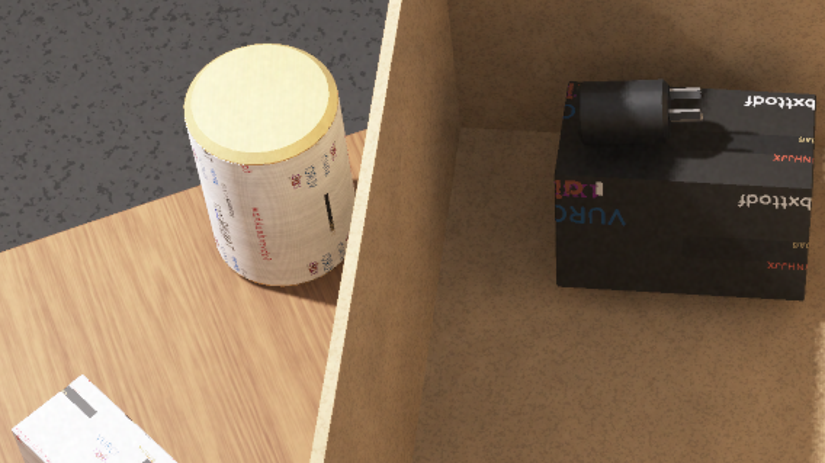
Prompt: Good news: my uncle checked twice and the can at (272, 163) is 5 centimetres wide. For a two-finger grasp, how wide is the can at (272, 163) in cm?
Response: 5

